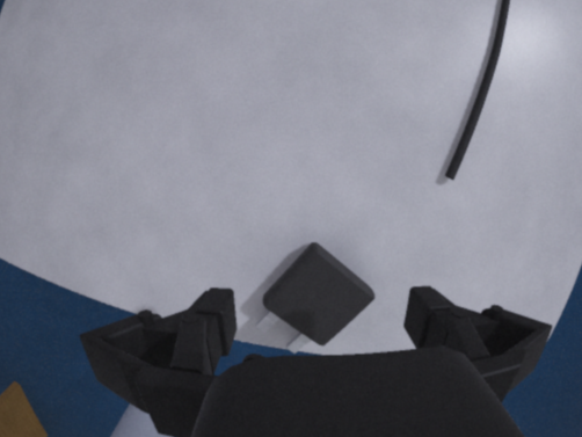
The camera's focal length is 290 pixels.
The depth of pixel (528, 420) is 1288 millimetres.
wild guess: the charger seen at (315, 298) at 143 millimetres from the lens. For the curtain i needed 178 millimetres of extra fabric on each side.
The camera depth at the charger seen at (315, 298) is 138 millimetres.
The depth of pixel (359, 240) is 145 millimetres.
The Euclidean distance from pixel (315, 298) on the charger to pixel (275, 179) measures 62 millimetres.
